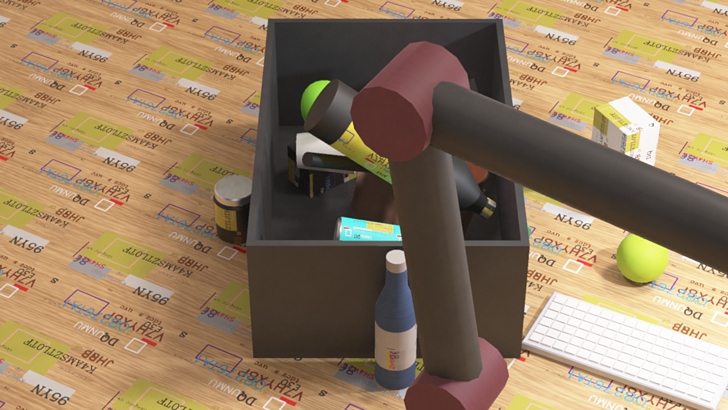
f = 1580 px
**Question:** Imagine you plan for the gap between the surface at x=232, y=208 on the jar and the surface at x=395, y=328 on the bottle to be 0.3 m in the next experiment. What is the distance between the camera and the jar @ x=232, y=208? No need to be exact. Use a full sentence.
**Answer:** The z-distance from the camera to the jar @ x=232, y=208 is 2.5 m.

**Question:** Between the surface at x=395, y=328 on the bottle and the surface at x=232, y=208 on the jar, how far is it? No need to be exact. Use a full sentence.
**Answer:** The straight-line distance between the surface at x=232, y=208 on the jar and the surface at x=395, y=328 on the bottle is 0.4 m.

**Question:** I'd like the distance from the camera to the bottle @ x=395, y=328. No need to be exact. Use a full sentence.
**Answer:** The range from the camera to the bottle @ x=395, y=328 is 2.2 m.

